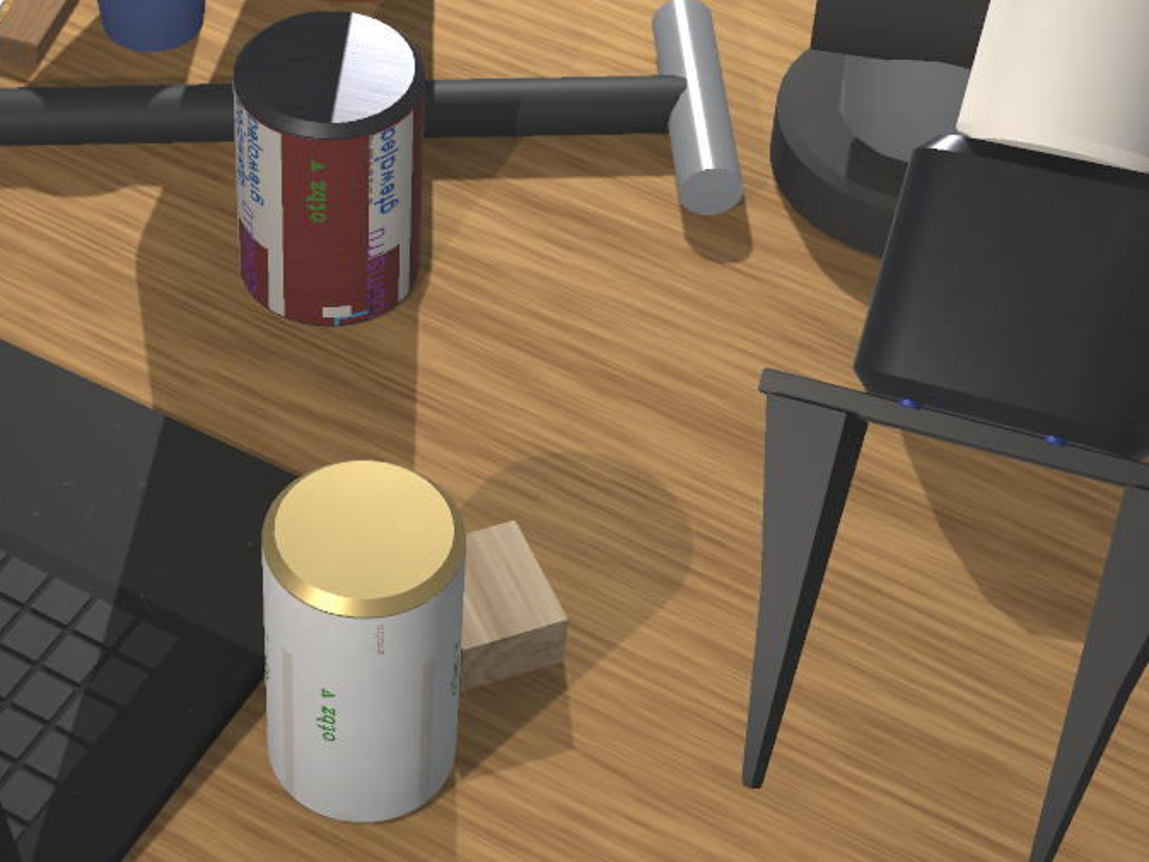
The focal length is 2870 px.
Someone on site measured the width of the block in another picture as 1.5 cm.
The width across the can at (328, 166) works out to 7.2 cm.
